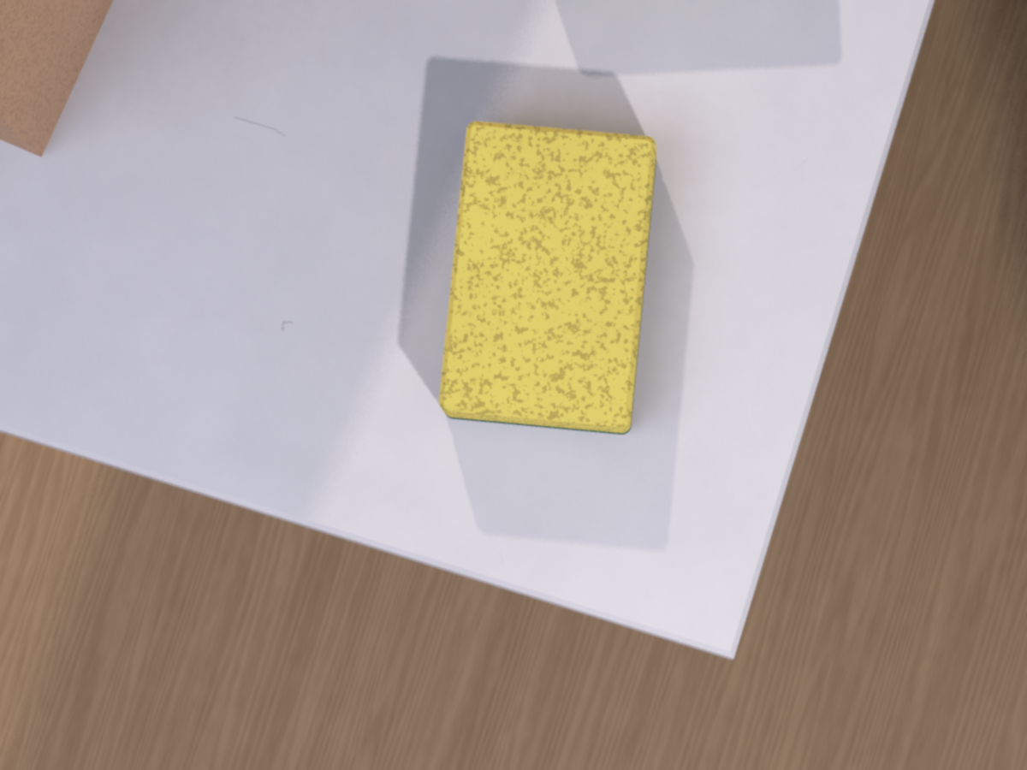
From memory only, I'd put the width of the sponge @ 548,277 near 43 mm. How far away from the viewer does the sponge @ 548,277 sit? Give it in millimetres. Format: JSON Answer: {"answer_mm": 1138}
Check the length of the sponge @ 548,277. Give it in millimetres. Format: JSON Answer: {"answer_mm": 111}
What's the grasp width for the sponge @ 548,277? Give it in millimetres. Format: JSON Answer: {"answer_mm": 71}
